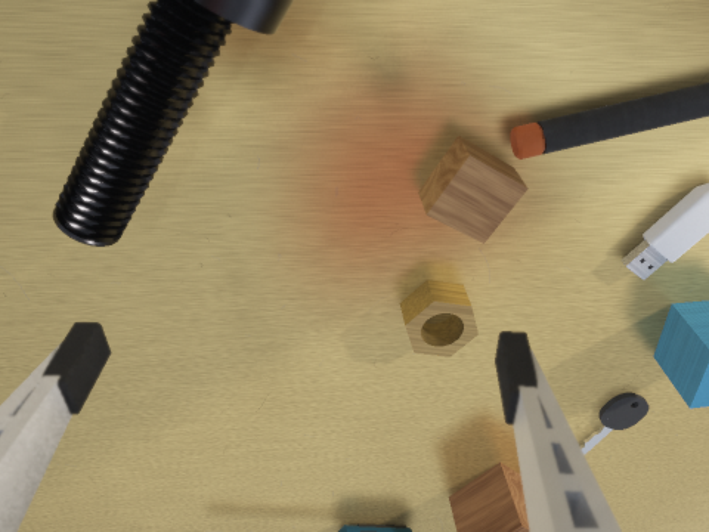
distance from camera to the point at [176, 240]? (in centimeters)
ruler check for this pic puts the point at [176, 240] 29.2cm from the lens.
I'll go with the given 29.2cm.
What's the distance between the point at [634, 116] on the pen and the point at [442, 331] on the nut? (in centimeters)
It comes to 14.4cm.
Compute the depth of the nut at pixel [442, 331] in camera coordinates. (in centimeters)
That's 33cm.
